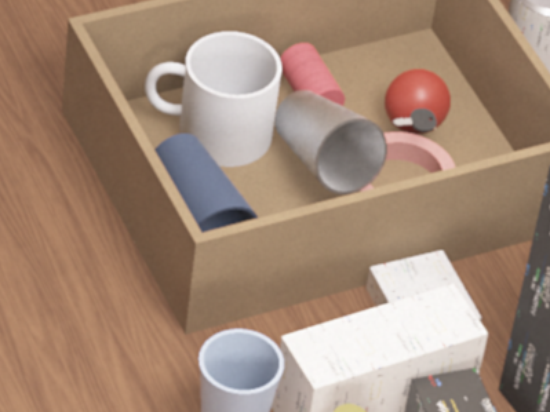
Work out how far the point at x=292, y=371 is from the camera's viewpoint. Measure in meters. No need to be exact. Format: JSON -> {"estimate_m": 2.6}
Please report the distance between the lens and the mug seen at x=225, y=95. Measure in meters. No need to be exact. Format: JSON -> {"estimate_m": 2.8}
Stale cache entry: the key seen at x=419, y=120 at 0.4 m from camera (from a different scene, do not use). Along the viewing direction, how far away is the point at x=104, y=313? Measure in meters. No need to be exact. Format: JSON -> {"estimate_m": 2.8}
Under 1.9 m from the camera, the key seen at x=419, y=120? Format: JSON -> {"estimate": false}
